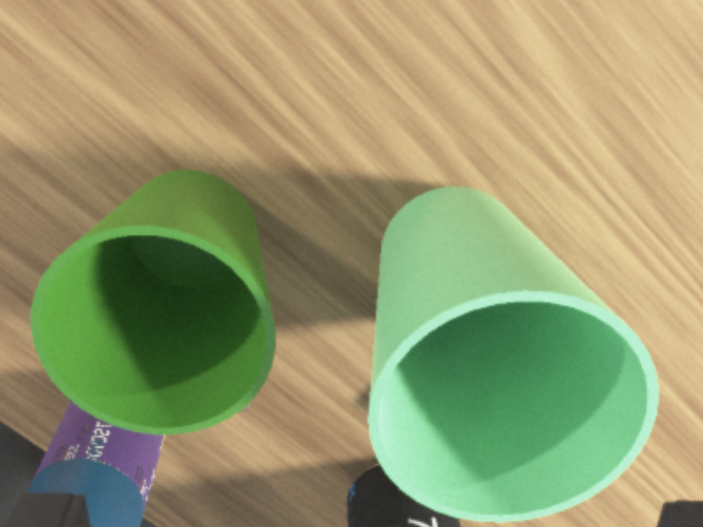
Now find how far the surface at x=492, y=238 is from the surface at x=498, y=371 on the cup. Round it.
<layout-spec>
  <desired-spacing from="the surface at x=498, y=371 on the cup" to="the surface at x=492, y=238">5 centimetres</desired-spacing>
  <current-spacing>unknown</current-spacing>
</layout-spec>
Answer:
~7 centimetres.
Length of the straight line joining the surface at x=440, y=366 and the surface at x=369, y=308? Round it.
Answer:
~5 centimetres.
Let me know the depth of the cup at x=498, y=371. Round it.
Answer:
~29 centimetres.
